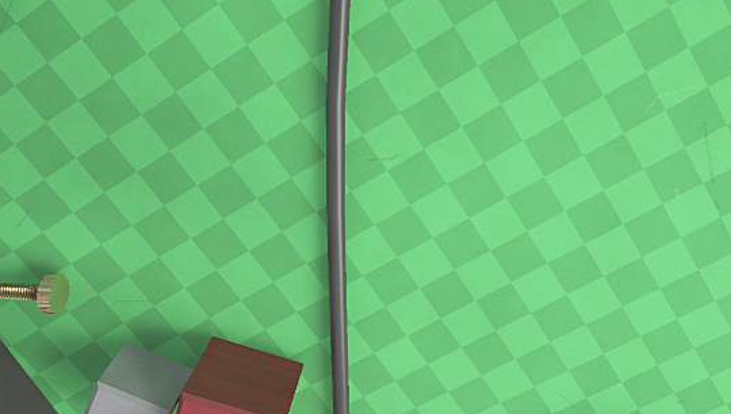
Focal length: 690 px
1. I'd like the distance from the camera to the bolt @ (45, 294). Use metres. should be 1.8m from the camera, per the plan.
0.215
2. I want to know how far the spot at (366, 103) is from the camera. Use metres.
0.193
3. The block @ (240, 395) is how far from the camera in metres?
0.207
